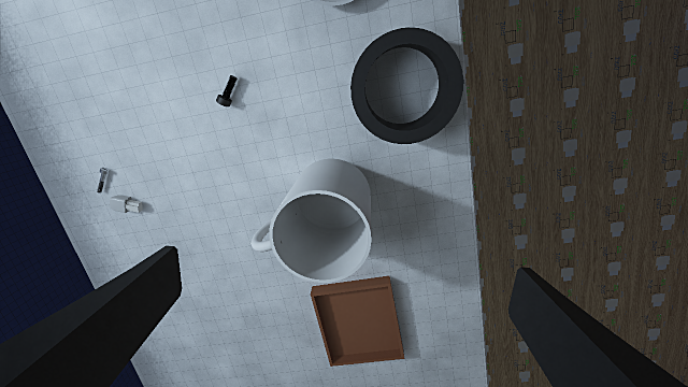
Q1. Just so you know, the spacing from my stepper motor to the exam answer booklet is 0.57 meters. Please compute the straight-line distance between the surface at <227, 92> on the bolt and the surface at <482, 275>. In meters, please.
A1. Approx. 1.35 meters.

